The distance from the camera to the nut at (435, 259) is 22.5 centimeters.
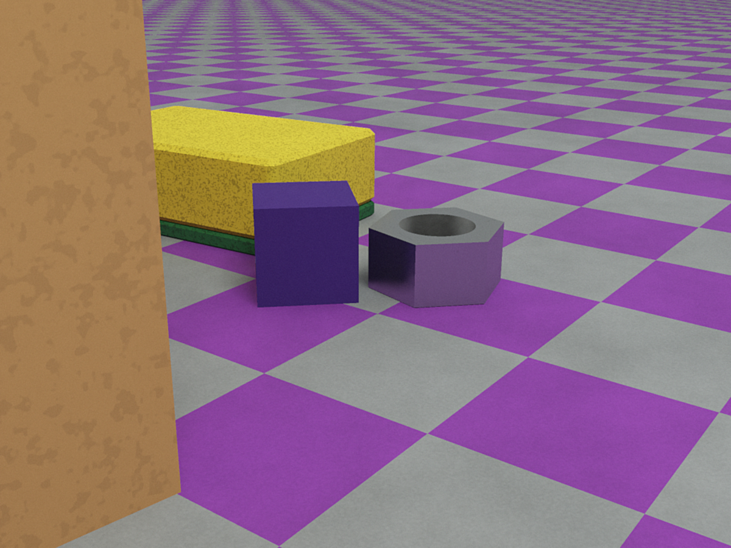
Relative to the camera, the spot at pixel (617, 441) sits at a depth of 16.7 centimeters.
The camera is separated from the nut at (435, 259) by 22.5 centimeters.
